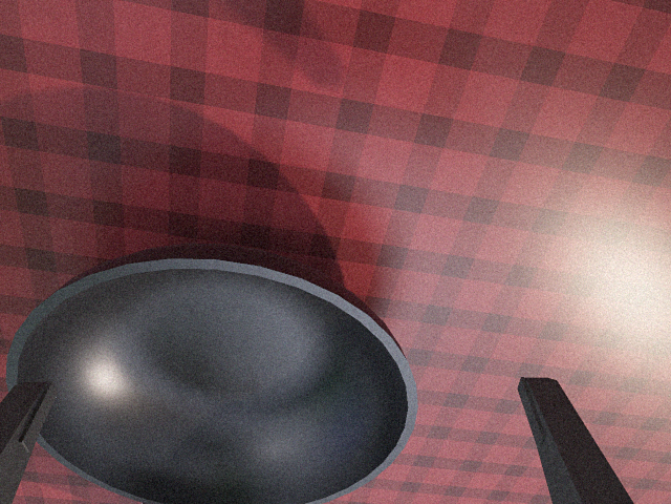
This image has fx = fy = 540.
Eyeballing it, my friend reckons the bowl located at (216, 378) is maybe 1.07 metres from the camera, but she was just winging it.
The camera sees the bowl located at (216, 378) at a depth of 0.2 metres.
